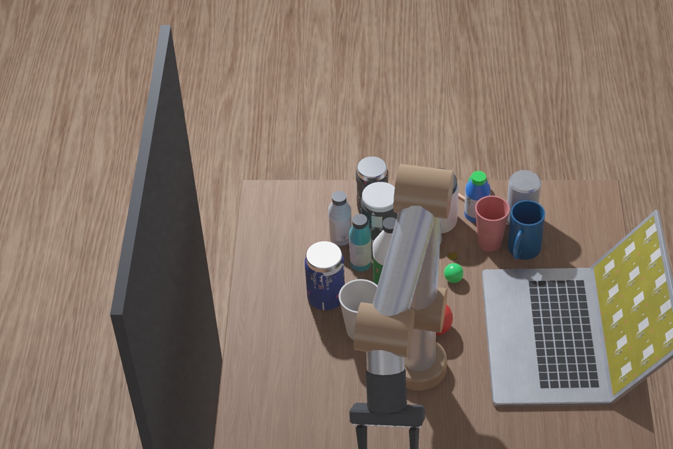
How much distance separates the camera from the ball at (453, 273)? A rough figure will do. about 2.8 m
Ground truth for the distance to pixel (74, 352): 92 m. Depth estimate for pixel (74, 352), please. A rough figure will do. 92 m can't be right. It looks like about 3.6 m.
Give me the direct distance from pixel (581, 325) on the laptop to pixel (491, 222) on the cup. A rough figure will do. about 0.3 m
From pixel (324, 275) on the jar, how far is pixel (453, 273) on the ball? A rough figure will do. about 0.3 m
